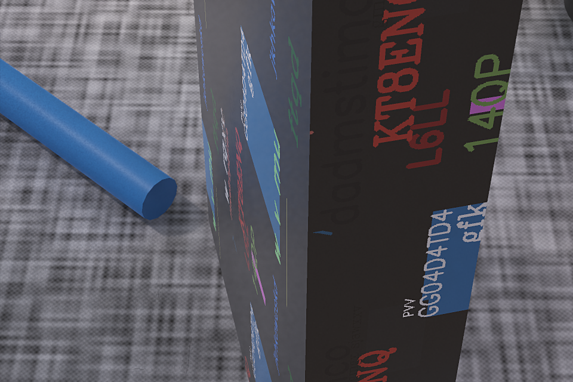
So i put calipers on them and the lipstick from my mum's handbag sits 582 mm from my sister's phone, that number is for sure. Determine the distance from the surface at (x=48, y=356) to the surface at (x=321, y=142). Approximately 304 mm.
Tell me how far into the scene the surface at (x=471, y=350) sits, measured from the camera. The camera is 580 mm from the surface at (x=471, y=350).
